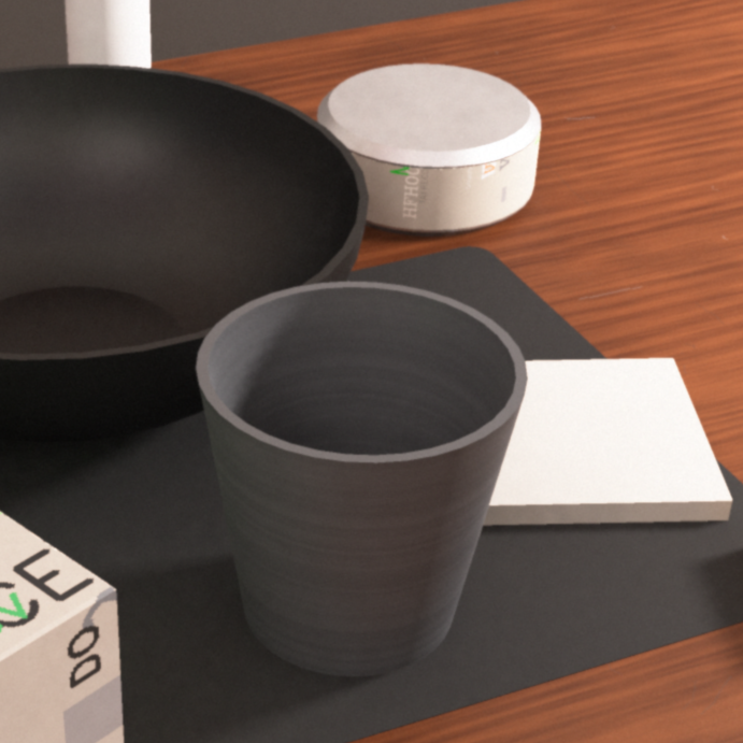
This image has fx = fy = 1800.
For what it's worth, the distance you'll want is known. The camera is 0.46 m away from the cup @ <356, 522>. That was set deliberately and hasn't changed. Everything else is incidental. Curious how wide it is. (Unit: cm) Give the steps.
Distance from the camera = 46.0 cm, as given
Edges: (222, 503), (507, 446)
Apparent span = √((507 − 222)² + (503 − 446)²) = 291 px
Physical span = distance from the camera × apparent span / focal length = 46.0 × 291 / 1800 = 7.4 cm
